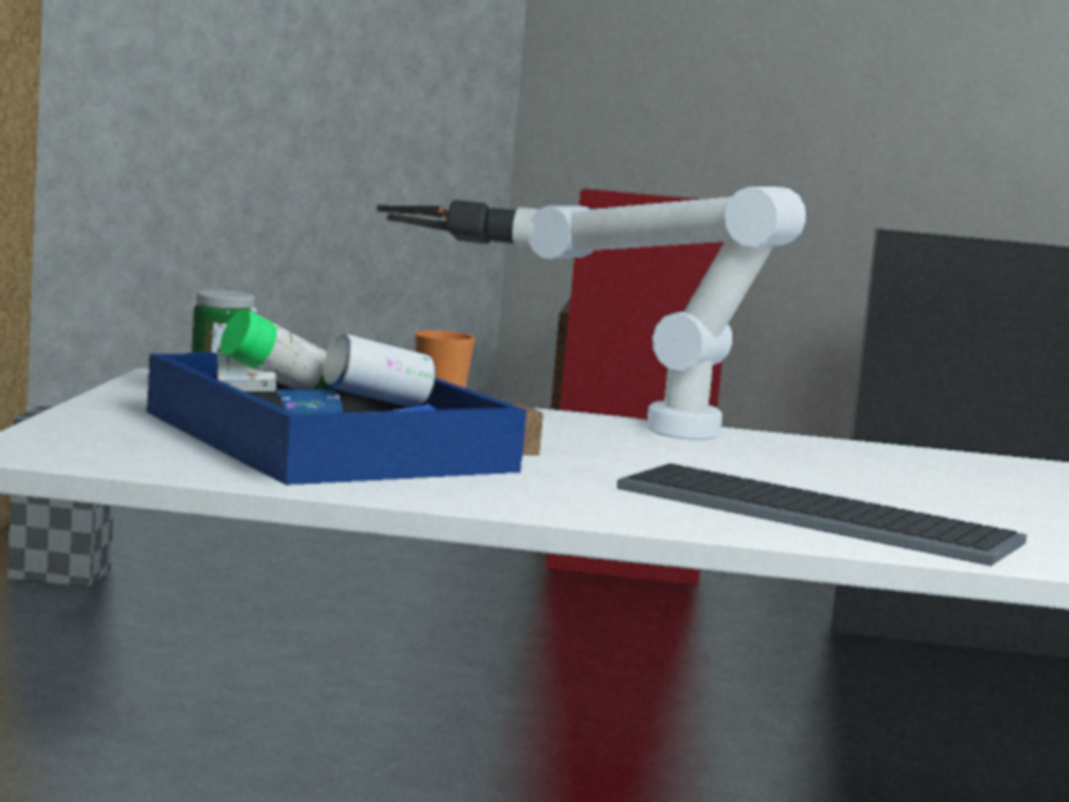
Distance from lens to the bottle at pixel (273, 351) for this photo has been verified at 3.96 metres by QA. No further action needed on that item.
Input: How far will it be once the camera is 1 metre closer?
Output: 2.96 metres
